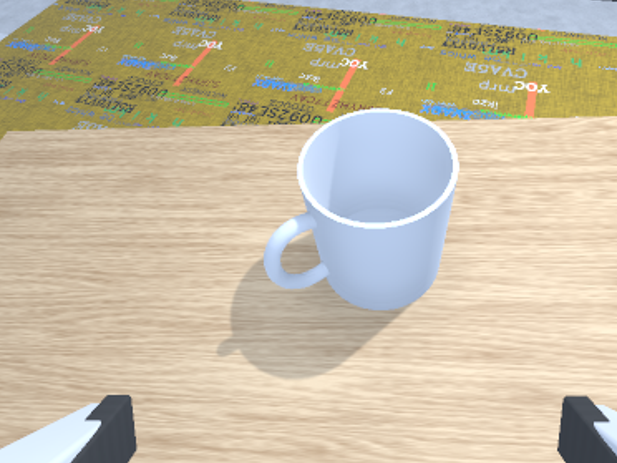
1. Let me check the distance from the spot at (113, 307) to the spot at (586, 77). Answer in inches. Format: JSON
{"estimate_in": 19.1}
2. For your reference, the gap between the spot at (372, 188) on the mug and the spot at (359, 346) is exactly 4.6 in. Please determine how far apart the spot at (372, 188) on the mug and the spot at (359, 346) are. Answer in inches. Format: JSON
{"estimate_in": 4.6}
